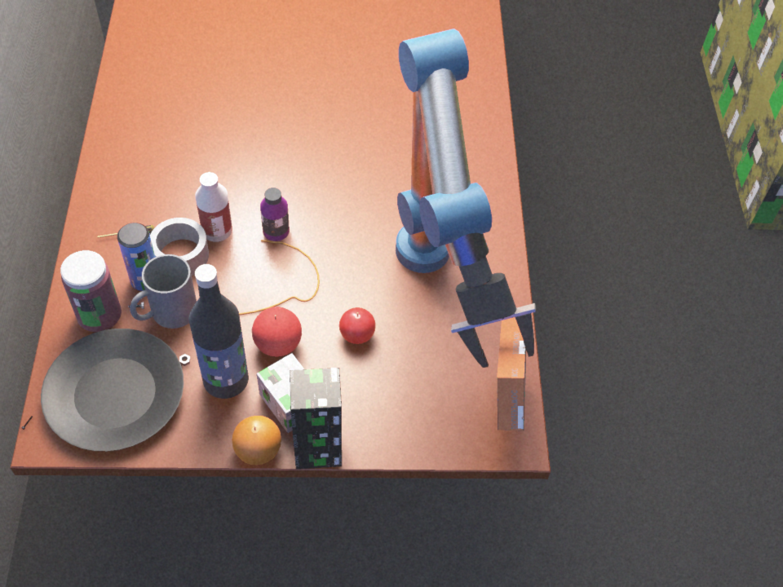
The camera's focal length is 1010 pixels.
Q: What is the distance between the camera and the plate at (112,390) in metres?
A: approx. 1.66 m
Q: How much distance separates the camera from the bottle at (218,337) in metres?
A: approx. 1.51 m
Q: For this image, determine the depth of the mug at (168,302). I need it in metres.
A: approx. 1.67 m
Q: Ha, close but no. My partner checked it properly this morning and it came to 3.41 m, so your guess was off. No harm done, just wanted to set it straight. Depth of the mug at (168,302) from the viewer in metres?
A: 3.41 m
